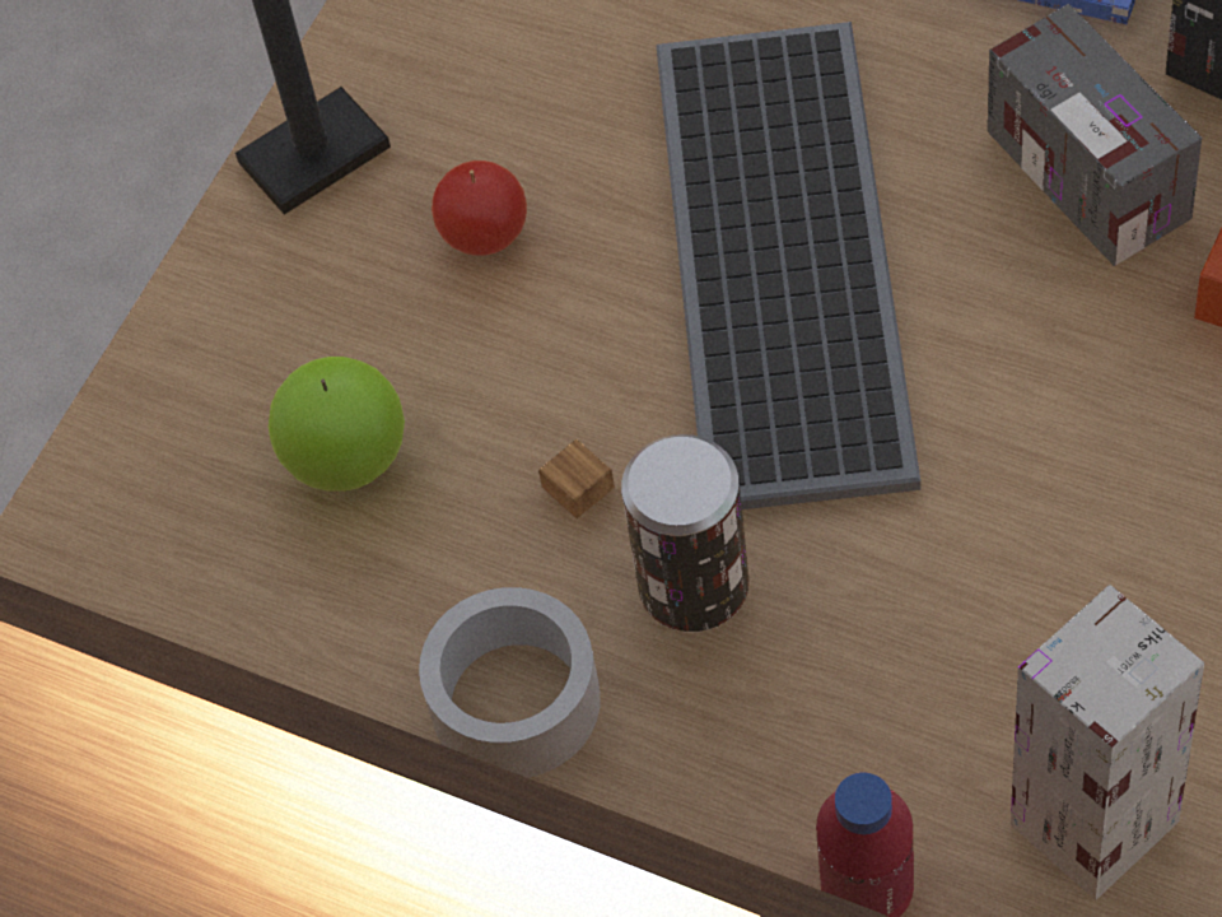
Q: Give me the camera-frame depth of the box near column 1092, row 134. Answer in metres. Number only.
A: 1.85
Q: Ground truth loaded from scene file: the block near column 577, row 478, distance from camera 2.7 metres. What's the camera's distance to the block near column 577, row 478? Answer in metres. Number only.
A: 2.7
